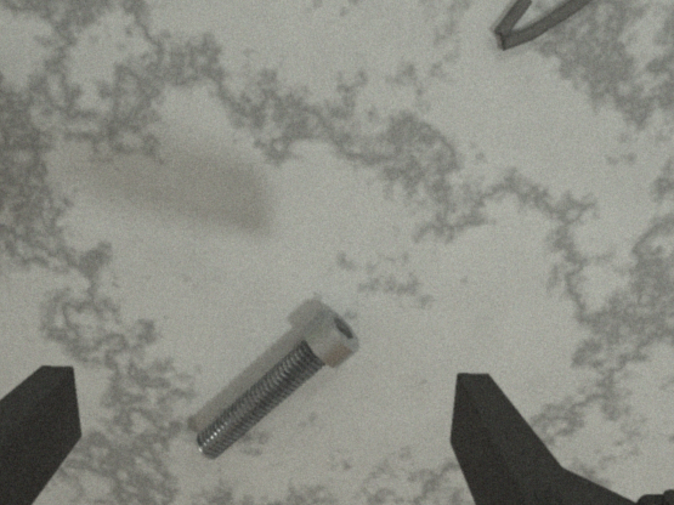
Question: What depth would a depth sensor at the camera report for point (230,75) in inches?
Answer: 8.2 in.

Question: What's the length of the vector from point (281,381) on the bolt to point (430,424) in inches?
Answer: 3.3 in.

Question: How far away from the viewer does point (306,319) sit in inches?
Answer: 9.5 in.

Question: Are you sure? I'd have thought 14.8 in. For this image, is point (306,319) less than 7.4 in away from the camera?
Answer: No.

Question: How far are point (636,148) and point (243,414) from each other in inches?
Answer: 8.4 in.

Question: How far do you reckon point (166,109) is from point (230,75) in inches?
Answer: 1.3 in.

